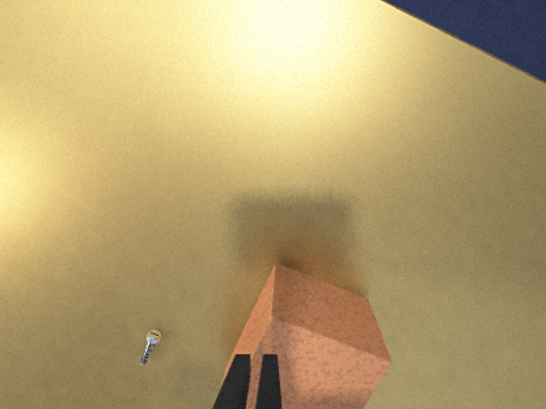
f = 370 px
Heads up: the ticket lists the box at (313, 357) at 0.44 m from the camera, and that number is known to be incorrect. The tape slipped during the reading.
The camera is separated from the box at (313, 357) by 0.243 m.
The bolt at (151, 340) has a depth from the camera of 0.324 m.
